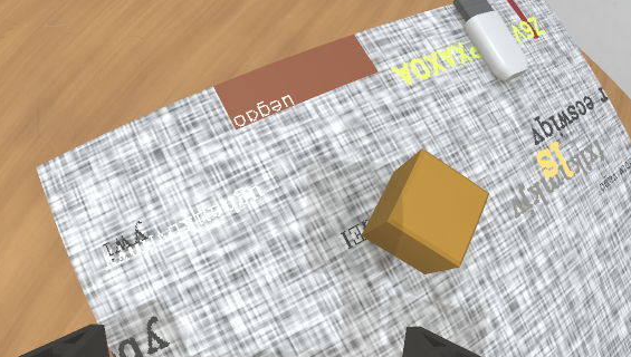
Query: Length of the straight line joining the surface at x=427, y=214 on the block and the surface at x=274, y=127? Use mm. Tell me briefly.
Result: They're about 73 millimeters apart.
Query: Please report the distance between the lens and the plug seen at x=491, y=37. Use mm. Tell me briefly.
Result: It's roughly 213 millimeters from the lens.
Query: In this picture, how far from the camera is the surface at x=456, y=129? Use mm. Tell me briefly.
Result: About 205 millimeters.
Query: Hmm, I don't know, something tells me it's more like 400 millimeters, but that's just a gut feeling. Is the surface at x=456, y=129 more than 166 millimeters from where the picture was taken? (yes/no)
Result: Yes.
